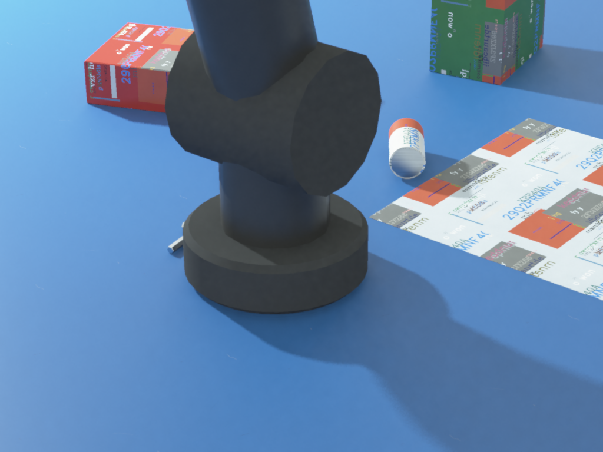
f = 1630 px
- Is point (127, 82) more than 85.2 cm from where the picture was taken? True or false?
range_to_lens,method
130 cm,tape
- True.
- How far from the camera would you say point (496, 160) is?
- 122.3 cm.
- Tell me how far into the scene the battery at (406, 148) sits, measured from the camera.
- 118.5 cm.
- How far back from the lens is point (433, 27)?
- 135.5 cm.
